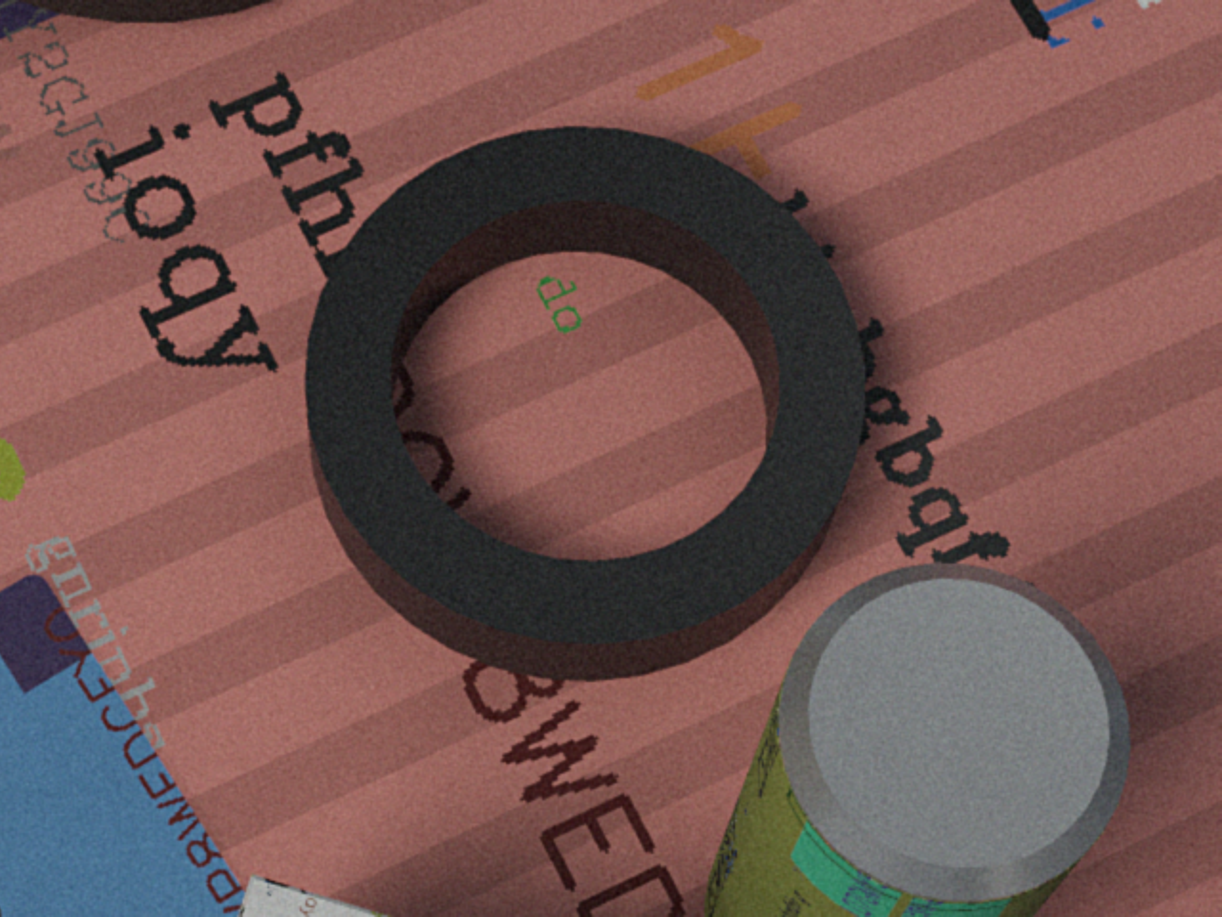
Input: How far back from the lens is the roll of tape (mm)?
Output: About 621 millimeters.
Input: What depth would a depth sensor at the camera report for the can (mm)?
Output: About 461 millimeters.
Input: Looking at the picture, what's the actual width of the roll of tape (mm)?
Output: About 108 millimeters.
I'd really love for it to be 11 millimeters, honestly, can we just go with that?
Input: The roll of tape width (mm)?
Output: About 108 millimeters.
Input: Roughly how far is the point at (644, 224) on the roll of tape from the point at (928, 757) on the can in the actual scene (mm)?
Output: About 187 millimeters.
